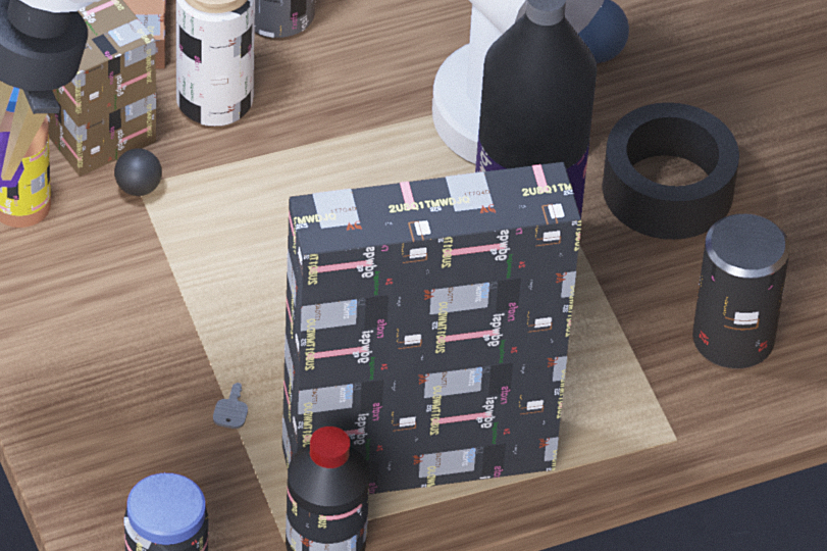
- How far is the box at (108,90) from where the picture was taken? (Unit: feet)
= 11.6
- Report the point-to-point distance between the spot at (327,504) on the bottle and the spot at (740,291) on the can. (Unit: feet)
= 1.3
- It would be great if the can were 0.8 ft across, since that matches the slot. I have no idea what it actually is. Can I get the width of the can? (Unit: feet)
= 0.2
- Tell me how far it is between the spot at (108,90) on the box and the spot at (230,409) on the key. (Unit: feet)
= 1
